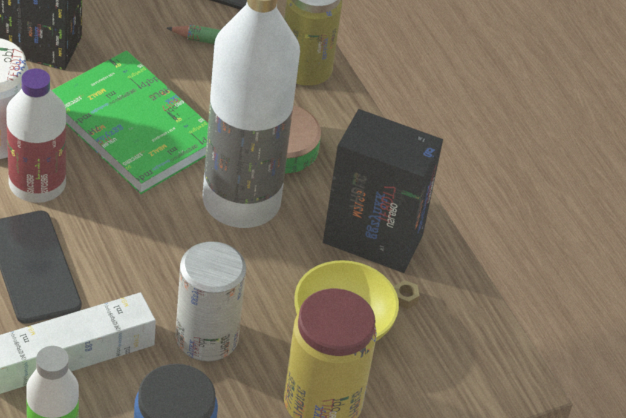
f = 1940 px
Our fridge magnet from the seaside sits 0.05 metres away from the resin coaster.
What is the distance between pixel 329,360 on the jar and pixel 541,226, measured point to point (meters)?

1.56

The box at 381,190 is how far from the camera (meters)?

2.04

